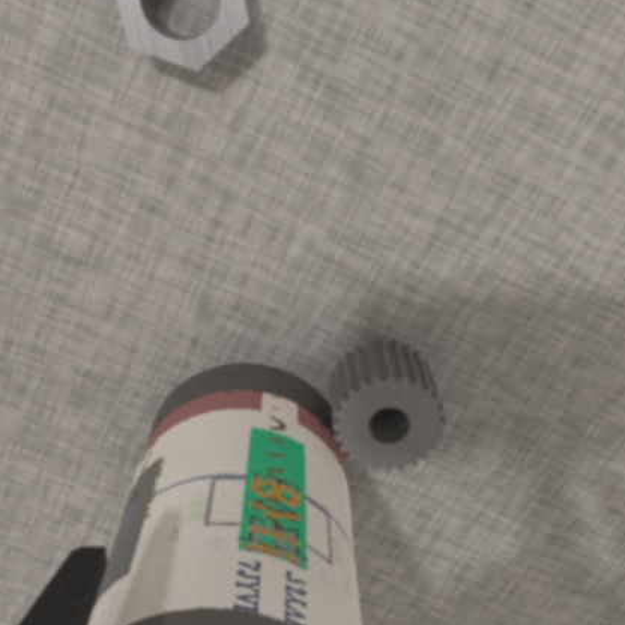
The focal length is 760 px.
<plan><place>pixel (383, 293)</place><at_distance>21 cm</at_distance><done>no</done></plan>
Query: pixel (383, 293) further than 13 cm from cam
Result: Yes
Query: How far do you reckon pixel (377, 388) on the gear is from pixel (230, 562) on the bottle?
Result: 6.3 cm
